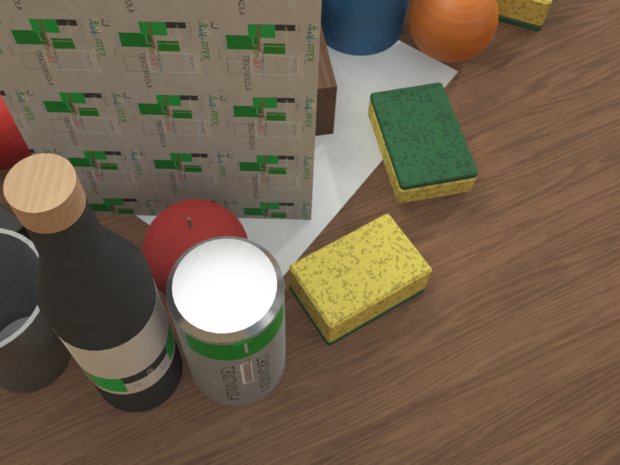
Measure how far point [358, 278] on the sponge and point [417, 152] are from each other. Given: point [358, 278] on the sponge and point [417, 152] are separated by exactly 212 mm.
212 mm
